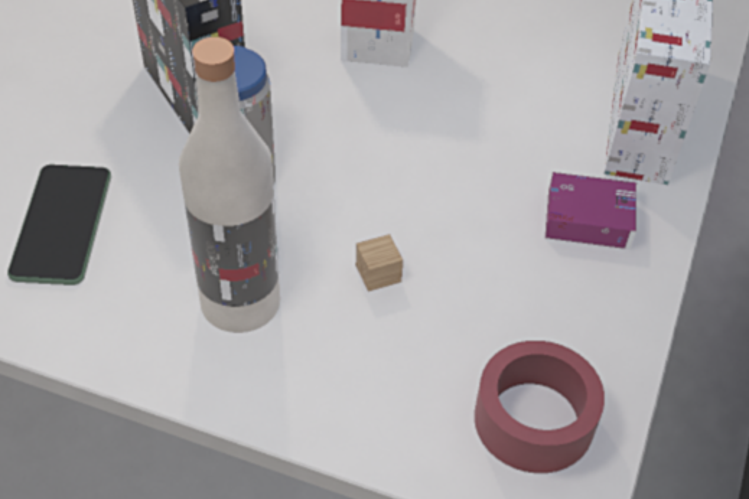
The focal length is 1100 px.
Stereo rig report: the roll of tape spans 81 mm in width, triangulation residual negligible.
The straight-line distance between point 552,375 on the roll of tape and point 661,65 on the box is 251 mm.
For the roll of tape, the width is 81 mm.
